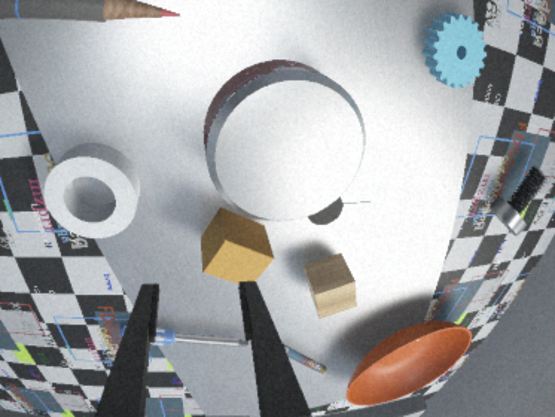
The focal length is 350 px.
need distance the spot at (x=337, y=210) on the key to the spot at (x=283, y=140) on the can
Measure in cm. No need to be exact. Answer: 9
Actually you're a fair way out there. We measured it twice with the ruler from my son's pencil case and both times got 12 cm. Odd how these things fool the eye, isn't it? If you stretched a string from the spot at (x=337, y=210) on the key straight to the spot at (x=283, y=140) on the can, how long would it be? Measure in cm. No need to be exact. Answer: 12
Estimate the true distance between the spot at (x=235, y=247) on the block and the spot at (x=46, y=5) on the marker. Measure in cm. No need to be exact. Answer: 22
